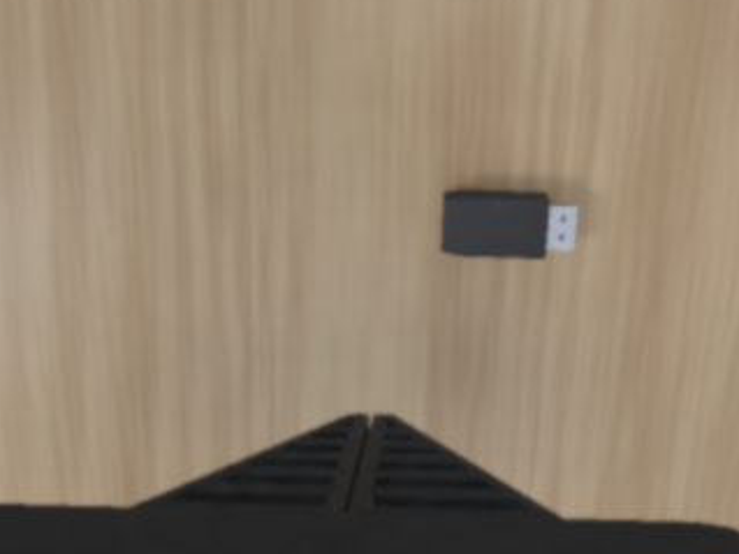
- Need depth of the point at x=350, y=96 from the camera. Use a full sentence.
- Seen from the camera, the point at x=350, y=96 lies at a depth of 25.3cm.
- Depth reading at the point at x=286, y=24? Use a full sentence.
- The camera is separated from the point at x=286, y=24 by 24.7cm.
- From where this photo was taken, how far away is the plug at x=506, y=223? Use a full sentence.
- The range from the camera to the plug at x=506, y=223 is 25.3cm.
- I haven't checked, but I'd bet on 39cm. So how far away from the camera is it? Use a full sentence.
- The distance between the lens and the plug at x=506, y=223 is 25.3cm.
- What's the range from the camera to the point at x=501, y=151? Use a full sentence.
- In camera coordinates, the point at x=501, y=151 has a depth of 25.6cm.
